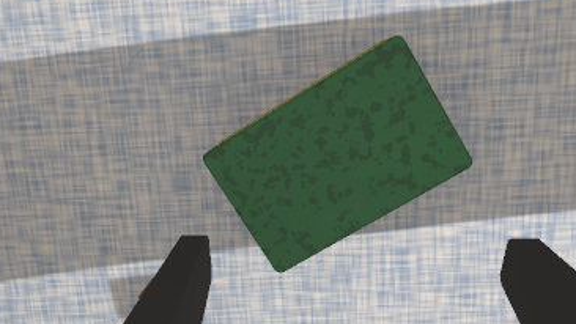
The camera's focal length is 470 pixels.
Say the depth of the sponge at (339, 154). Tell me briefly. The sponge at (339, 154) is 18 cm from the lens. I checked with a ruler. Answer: 18 cm, as you mentioned.
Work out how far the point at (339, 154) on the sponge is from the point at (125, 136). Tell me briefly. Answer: It comes to 10 cm.
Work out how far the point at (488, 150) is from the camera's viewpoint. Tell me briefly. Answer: The depth is 21 cm.
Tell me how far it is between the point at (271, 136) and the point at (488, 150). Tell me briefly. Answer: It comes to 10 cm.
